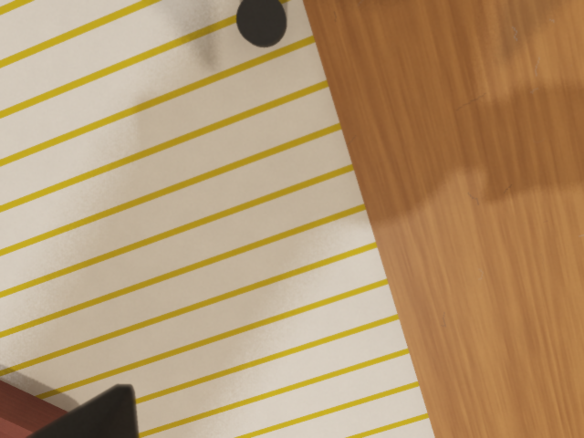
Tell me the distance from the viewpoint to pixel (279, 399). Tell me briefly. It's about 23.4 centimetres away.
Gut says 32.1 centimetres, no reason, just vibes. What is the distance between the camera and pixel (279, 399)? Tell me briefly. It's about 23.4 centimetres away.
